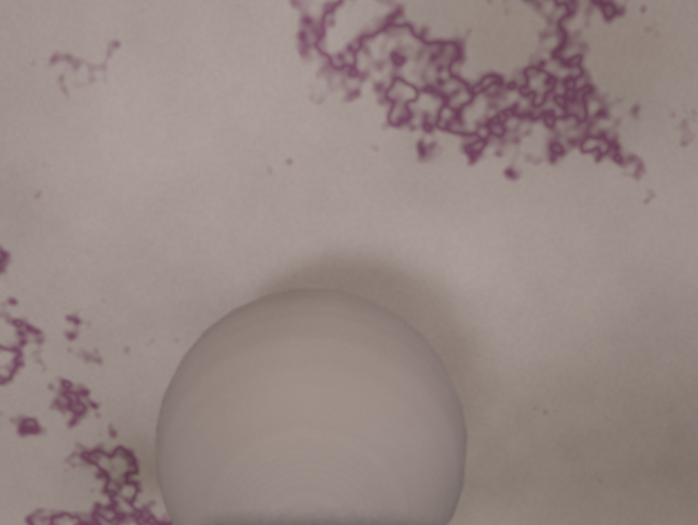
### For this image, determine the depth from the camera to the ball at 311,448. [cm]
roughly 9.2 centimeters

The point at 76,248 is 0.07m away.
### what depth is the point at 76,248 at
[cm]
7 centimeters

